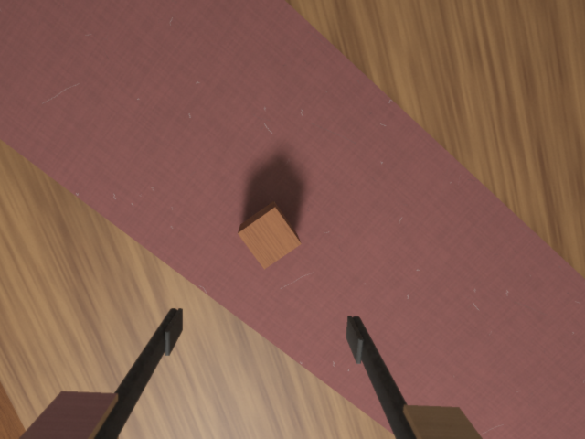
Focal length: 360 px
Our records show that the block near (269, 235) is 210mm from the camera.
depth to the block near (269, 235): 210mm
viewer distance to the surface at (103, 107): 214mm
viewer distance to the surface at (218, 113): 221mm
